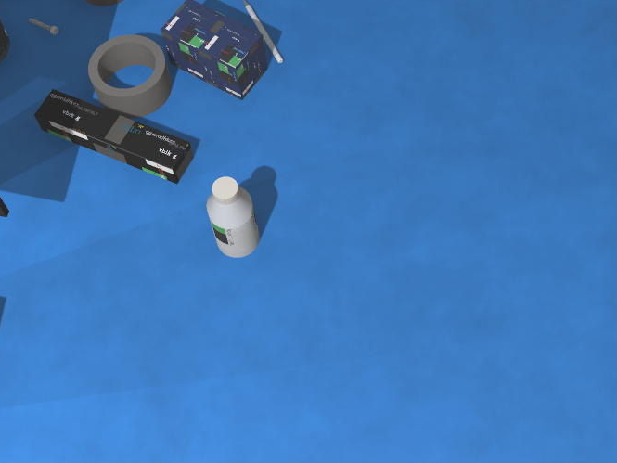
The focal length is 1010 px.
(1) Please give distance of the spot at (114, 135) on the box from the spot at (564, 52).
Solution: 61.5 cm
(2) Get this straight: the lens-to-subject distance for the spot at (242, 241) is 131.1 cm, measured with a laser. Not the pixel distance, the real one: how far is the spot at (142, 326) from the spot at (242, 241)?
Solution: 16.7 cm
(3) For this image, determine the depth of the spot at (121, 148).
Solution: 139.3 cm
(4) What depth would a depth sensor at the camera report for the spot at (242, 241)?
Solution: 131.1 cm
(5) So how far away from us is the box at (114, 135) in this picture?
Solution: 140.3 cm
